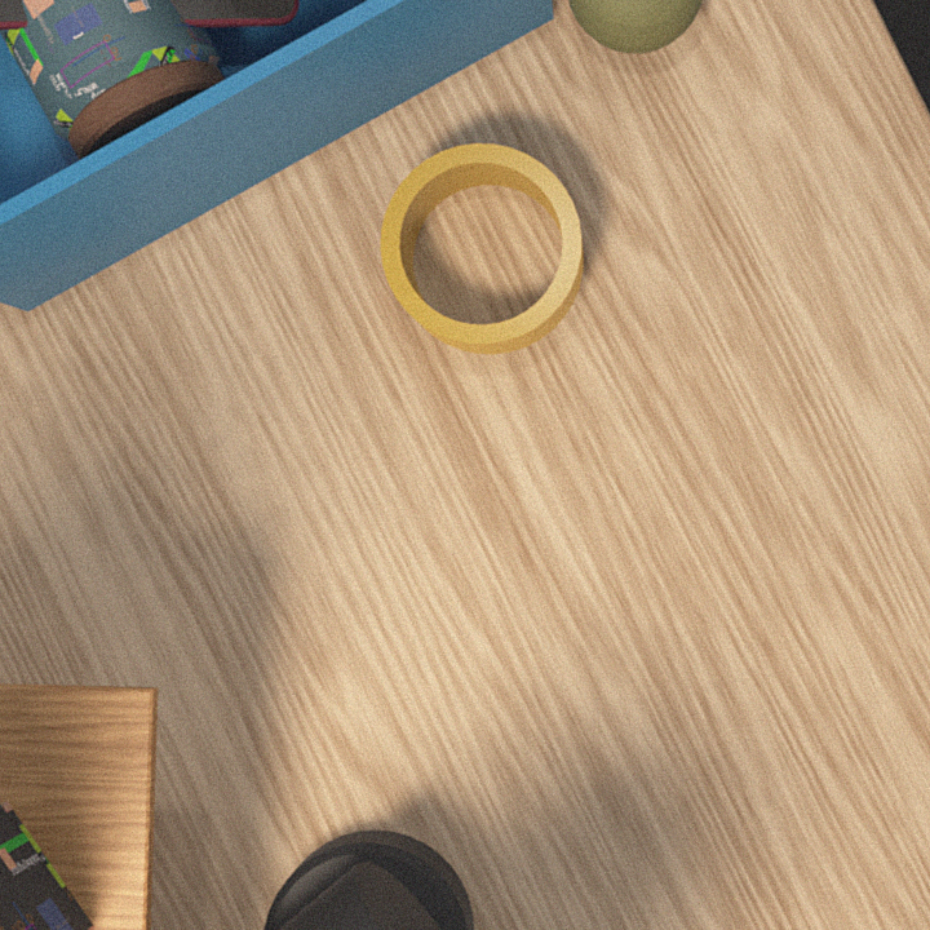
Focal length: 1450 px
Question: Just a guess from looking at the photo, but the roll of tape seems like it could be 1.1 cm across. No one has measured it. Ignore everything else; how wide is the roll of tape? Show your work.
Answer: Depth ≈ 68.2 cm
Opposite edges: (410, 173), (559, 322)
Apparent size = √((559 - 410)² + (322 - 173)²) = 211 px
Actual size = depth · apparent size / focal length = 68.2 · 211 / 1450 = 9.9 cm
